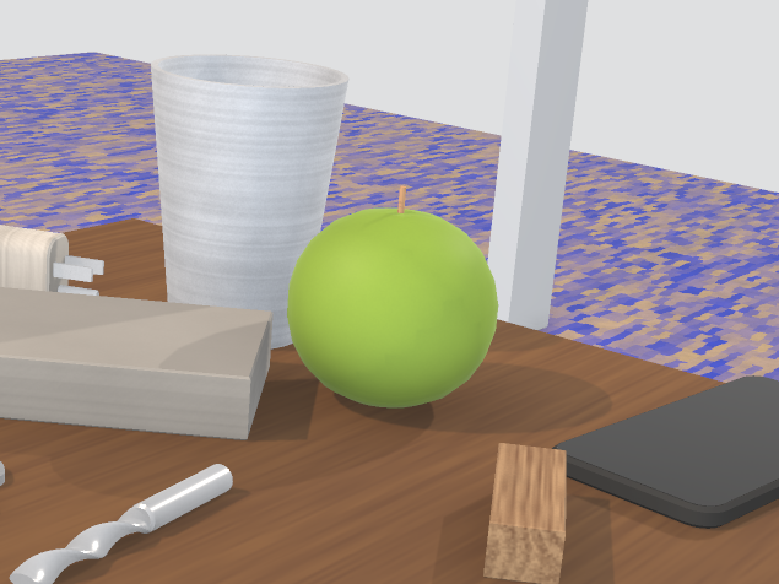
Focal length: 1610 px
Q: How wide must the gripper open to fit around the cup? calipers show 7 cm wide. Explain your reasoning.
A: Real size = 7.0 cm, as given
So the width is 7.0 cm.
